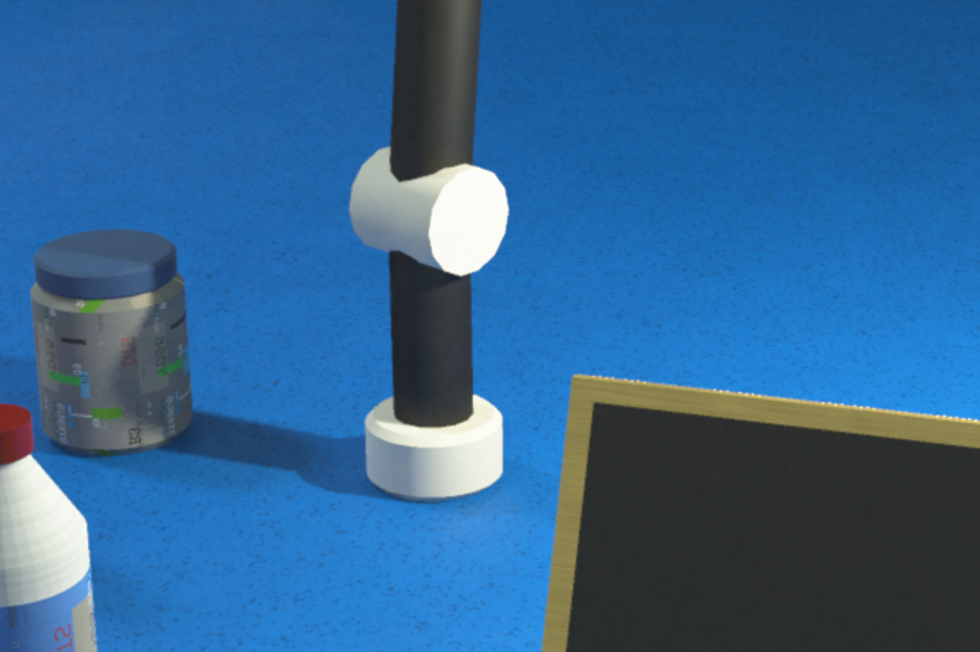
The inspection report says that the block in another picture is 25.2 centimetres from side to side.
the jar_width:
7.8 centimetres
